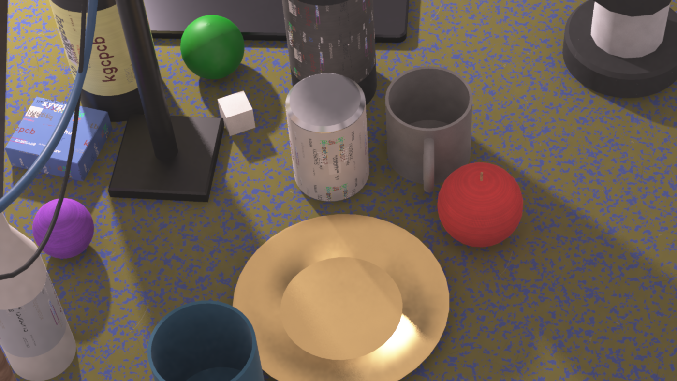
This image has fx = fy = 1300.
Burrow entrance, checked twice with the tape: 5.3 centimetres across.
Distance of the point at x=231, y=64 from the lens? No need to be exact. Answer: 133 centimetres or so.
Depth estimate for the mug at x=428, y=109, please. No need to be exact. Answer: 130 centimetres.
